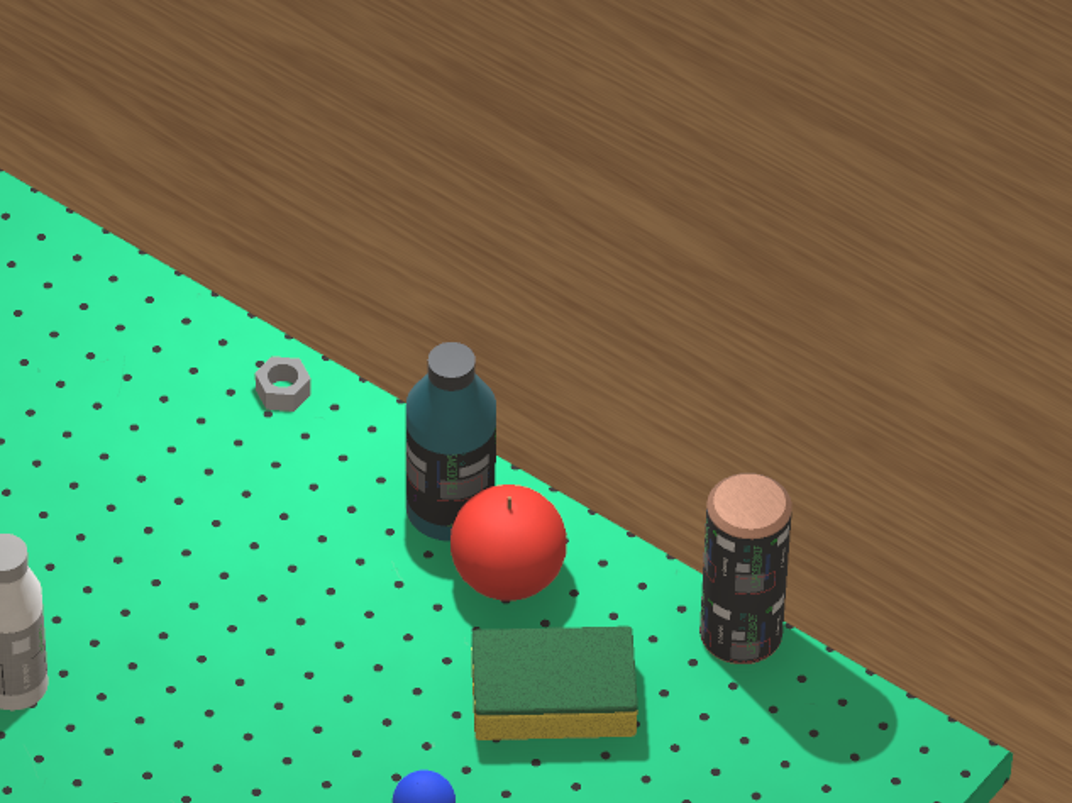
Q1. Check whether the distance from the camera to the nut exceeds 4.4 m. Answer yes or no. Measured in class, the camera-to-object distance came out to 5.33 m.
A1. Yes.

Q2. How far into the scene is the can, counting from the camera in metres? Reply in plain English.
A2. The depth of the can is 5.03 m.

